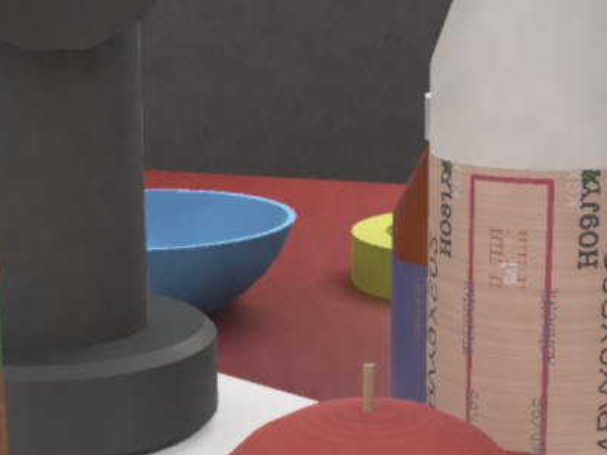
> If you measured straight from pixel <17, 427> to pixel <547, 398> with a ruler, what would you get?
Approx. 7.5 inches
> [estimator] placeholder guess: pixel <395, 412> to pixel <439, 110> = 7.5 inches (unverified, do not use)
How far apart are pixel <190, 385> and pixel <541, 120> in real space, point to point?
Approx. 7.6 inches
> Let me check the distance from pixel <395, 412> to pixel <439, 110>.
Approx. 4 inches
